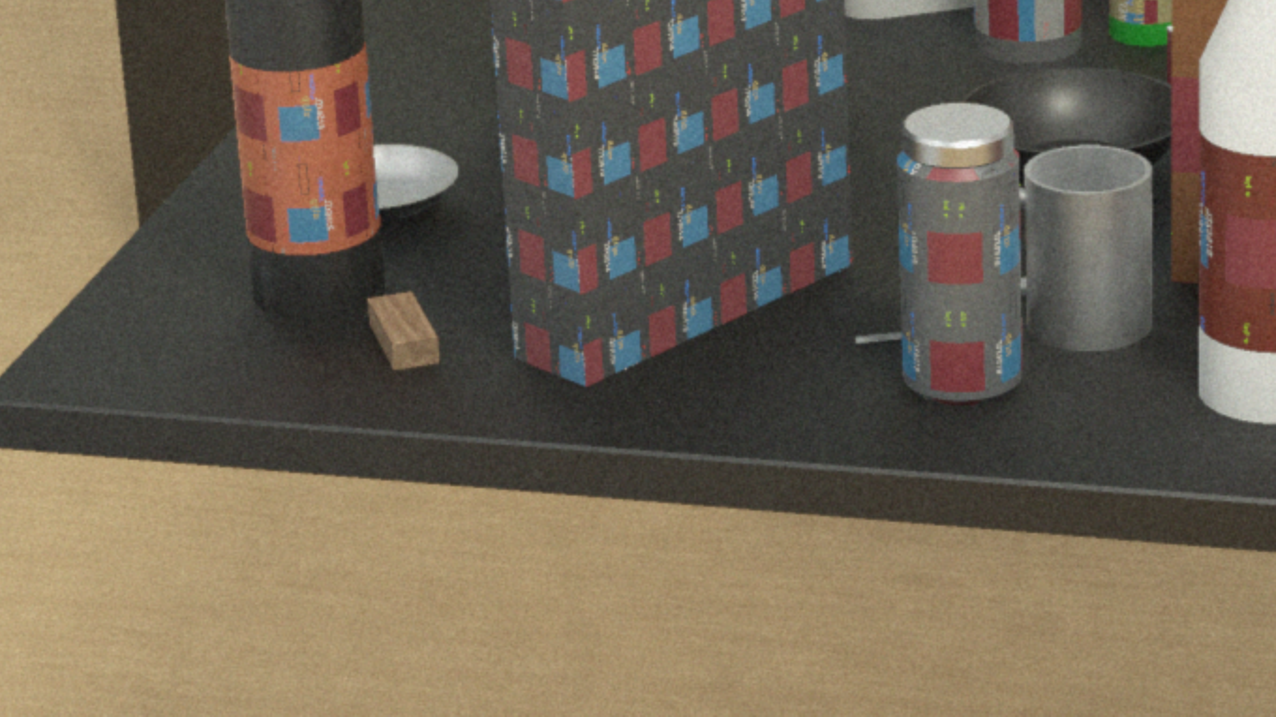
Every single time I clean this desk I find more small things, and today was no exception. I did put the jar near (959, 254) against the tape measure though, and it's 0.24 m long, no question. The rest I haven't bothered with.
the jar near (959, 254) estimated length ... 0.24 m.
